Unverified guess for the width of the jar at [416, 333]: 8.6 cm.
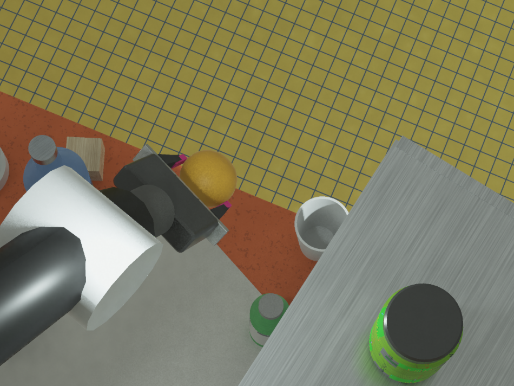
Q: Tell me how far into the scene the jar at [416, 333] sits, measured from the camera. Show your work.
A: Actual size ≈ 7.1 cm
Endpoints: (385, 303), (445, 361)
Size in the image = sqrt((445 - 385)^2 + (361 - 303)^2) = 83 px
Focal length ≈ 1350 px
Distance = focal length * actual size / size in the image = 1350 * 7.1 / 83 = 115.5 cm
